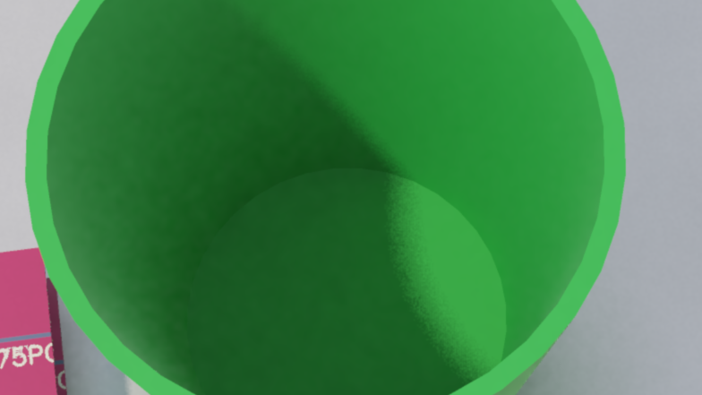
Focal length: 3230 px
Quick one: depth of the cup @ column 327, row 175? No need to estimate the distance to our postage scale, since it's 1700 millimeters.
543 millimeters.

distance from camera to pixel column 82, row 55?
462 millimeters.

